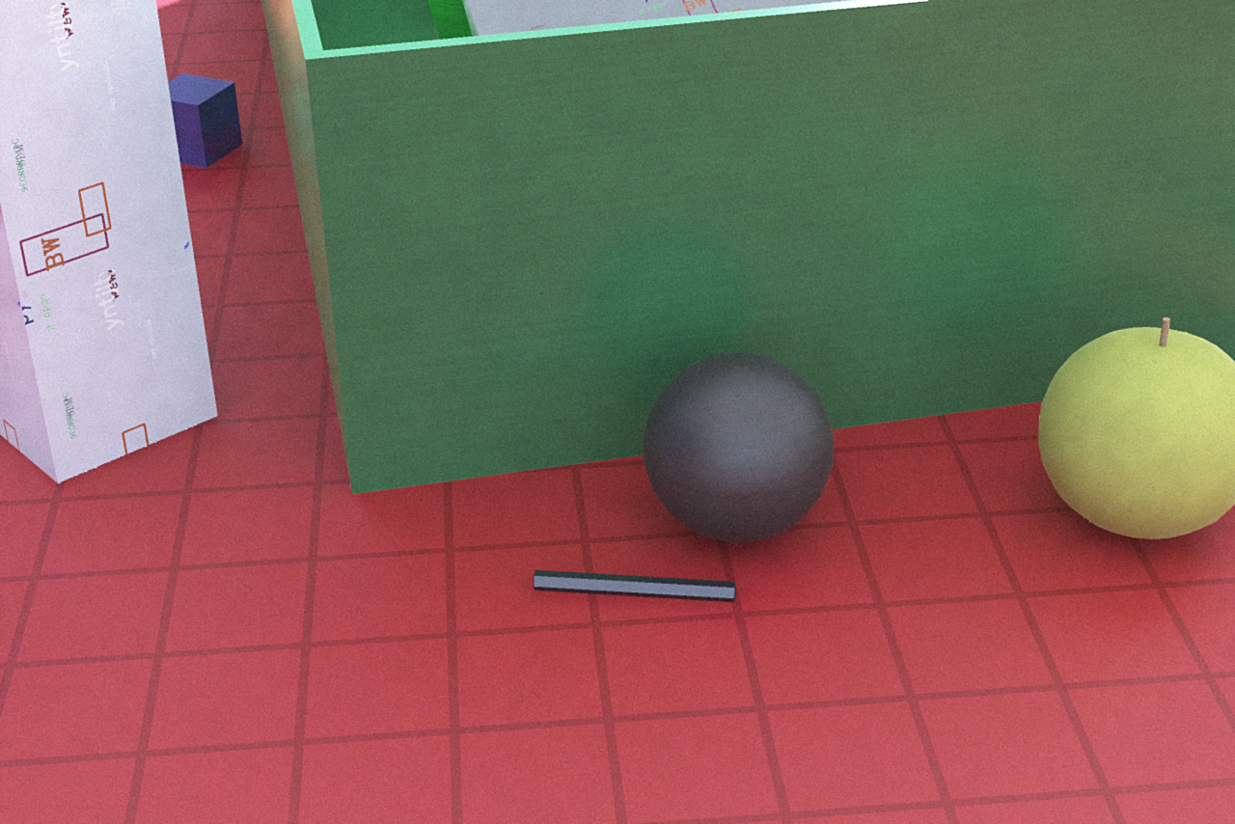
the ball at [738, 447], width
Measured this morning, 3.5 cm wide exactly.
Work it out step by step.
Physical span = 3.5 cm, as given
Answer: 3.5 cm
